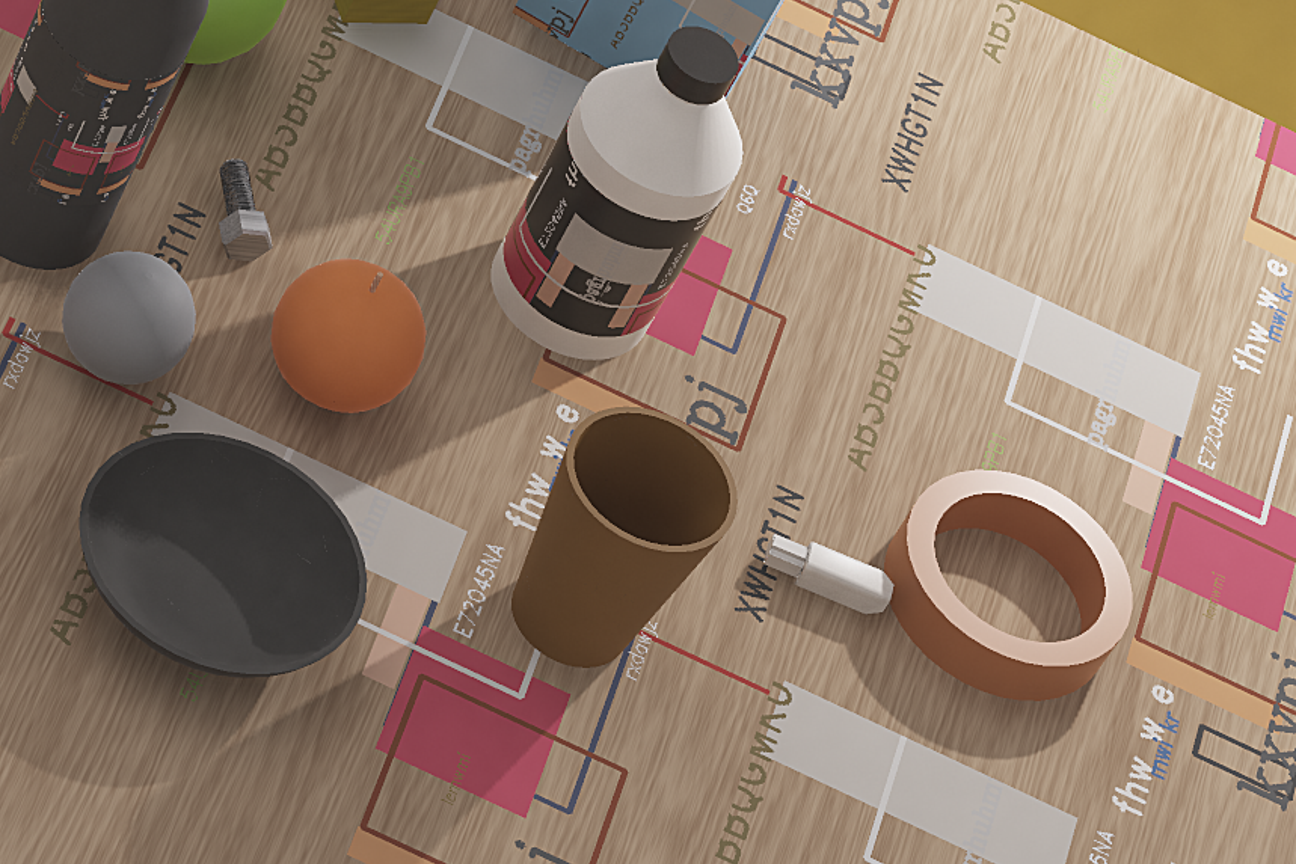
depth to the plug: 2.42 m
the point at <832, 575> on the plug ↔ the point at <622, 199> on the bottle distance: 0.17 m
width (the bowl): 0.12 m
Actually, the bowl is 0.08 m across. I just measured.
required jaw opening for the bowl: 0.08 m
